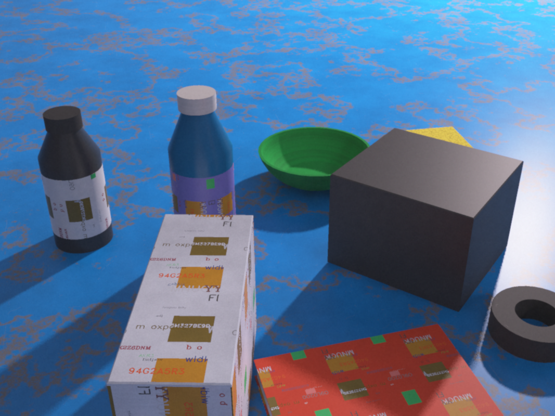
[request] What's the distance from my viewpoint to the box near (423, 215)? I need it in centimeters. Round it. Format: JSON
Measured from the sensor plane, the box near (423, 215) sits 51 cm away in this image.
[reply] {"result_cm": 51}
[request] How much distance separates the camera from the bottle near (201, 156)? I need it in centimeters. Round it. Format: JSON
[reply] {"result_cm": 53}
